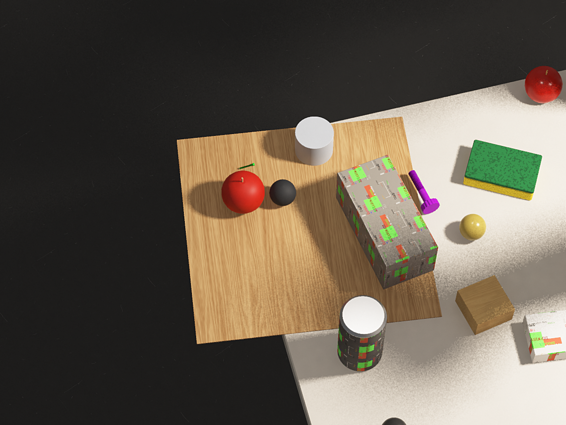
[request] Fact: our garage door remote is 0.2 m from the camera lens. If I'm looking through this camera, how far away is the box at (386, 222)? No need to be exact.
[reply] 2.1 m
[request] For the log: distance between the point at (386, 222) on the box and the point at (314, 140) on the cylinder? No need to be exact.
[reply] 0.2 m
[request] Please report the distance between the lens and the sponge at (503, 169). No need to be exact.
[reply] 2.2 m
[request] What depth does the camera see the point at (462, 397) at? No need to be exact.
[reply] 2 m
